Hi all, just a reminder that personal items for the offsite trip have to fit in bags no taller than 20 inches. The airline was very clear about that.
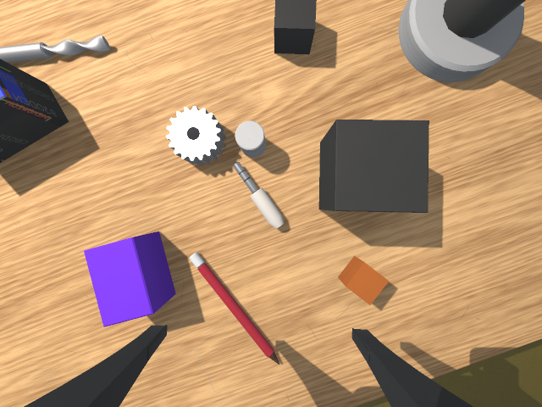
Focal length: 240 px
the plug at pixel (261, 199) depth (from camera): 7.9 inches
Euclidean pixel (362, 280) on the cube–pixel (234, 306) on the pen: 4.2 inches
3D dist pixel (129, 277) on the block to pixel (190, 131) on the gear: 4.7 inches
